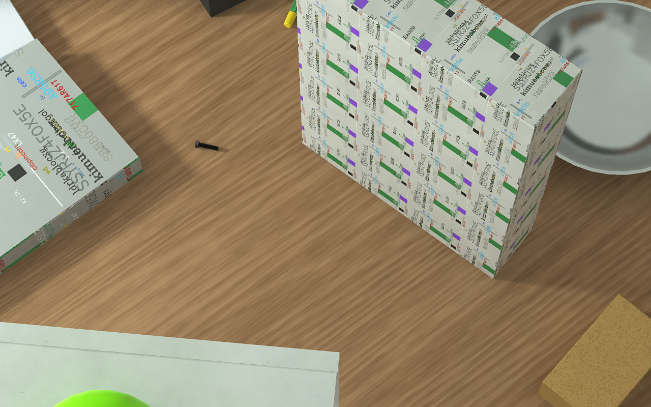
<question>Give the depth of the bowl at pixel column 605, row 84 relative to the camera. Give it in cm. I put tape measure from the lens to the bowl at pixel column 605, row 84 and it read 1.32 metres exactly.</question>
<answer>132 centimetres</answer>
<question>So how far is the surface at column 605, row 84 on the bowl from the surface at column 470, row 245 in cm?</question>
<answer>around 21 centimetres</answer>
